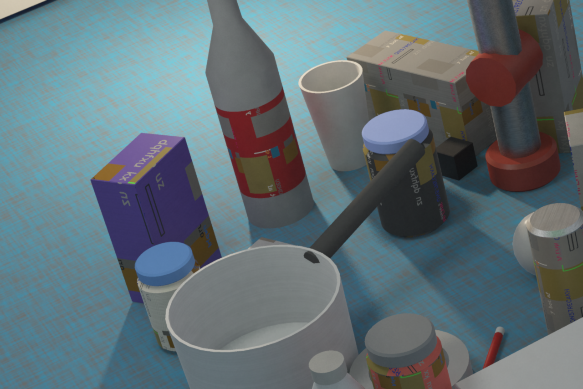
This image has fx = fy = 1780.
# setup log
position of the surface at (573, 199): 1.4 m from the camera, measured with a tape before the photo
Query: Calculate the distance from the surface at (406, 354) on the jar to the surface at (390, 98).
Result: ~0.45 m
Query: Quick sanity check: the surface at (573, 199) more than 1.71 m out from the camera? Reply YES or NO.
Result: NO
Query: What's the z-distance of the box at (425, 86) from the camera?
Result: ~1.48 m
